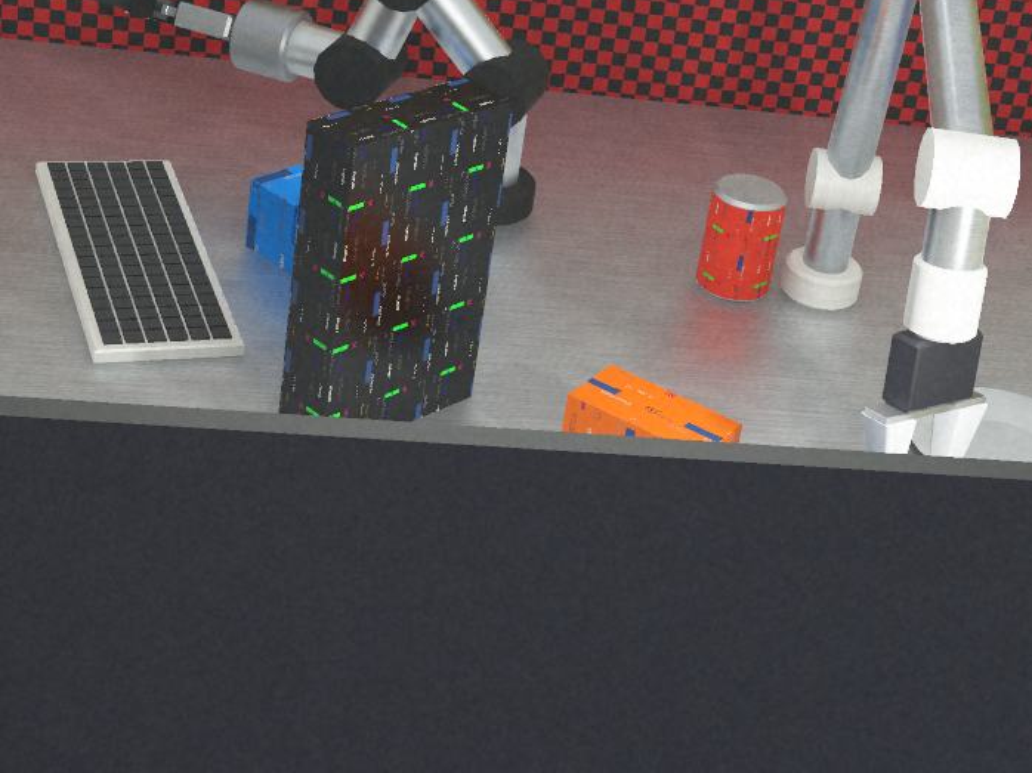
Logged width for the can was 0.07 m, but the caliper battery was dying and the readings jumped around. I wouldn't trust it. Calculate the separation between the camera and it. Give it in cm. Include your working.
Physical size ≈ 7.1 cm
Endpoints: (706, 231), (777, 245)
Size in pixels = √((777 − 706)² + (245 − 231)²) = 72 px
Focal length ≈ 2290 px
Distance = focal length × physical size / size in pixels = 2290 × 7.1 / 72 = 225.8 cm
